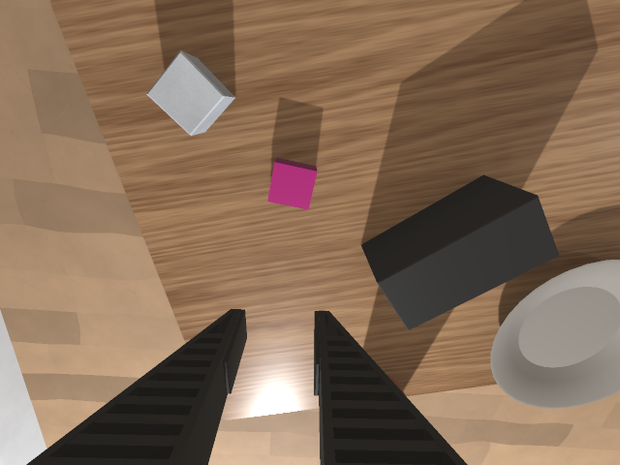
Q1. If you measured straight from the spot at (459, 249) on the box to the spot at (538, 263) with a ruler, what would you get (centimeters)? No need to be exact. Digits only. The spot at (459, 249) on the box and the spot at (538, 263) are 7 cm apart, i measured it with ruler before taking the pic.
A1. 7

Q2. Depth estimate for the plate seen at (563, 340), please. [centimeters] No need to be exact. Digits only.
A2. 38

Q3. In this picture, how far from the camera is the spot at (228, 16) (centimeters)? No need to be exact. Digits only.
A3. 25

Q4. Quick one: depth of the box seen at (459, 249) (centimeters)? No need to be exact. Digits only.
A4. 25

